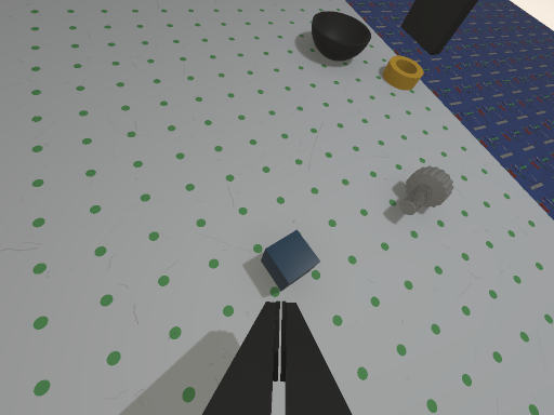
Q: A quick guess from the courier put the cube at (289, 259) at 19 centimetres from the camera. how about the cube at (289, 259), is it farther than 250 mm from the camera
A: no
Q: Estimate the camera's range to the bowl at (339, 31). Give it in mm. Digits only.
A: 375
